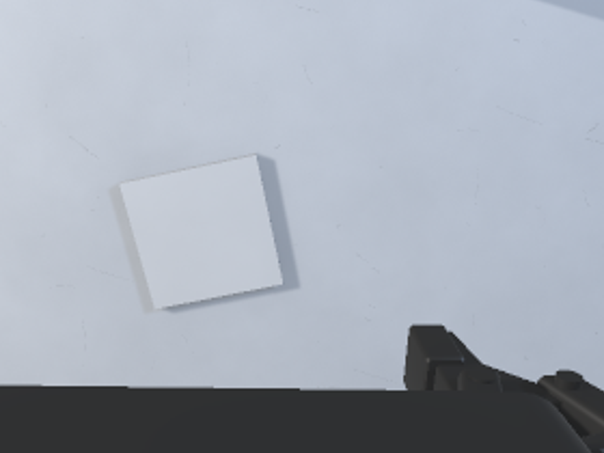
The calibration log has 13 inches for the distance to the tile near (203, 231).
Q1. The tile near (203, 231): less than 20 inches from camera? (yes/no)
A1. Yes.

